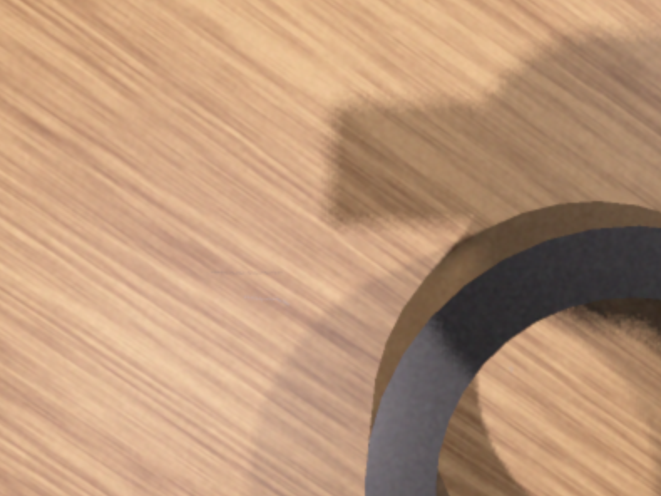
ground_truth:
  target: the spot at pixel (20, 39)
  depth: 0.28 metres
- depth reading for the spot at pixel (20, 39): 0.28 metres.
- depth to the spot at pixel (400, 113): 0.277 metres.
